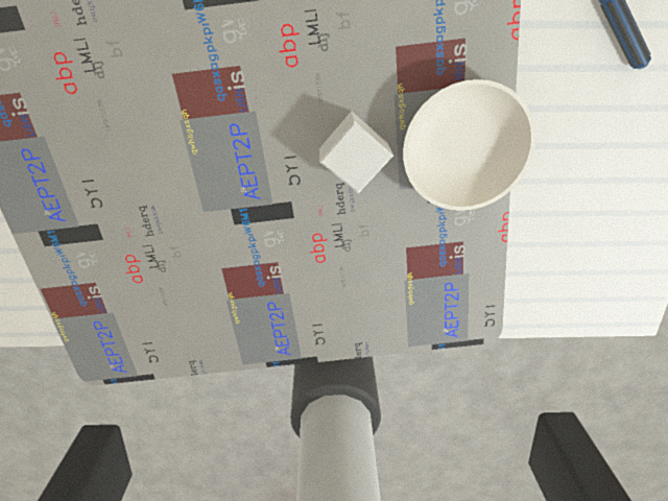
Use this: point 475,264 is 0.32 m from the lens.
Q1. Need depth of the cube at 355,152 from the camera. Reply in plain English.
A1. The depth is 0.255 m.

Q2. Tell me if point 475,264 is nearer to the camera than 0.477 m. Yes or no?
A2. Yes.

